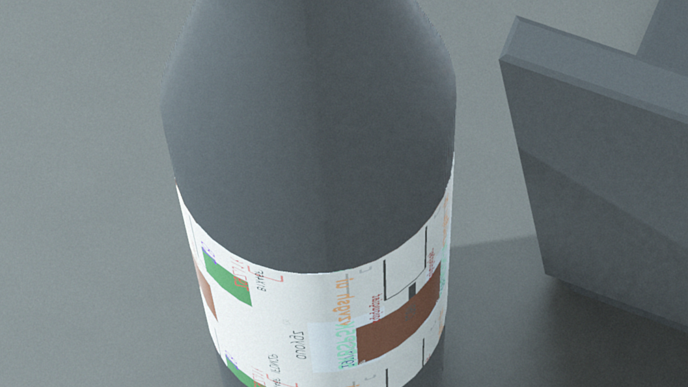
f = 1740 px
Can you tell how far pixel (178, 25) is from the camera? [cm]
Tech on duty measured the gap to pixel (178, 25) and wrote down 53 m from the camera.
It looks closer to 53 cm, so I'd double-check that 53 m.
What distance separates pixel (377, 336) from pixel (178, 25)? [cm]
approx. 17 cm
